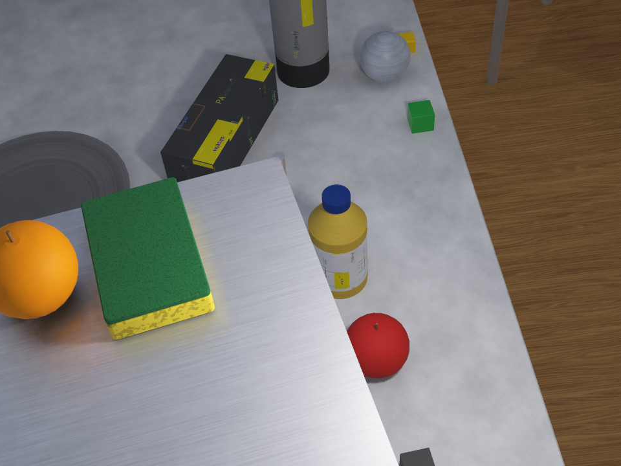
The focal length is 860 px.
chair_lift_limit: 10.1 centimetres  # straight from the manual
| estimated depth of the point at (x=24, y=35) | 133.3 centimetres |
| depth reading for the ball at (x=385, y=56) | 116 centimetres |
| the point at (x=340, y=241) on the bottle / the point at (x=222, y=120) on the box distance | 27.6 centimetres |
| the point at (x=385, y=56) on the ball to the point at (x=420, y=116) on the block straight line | 10.3 centimetres |
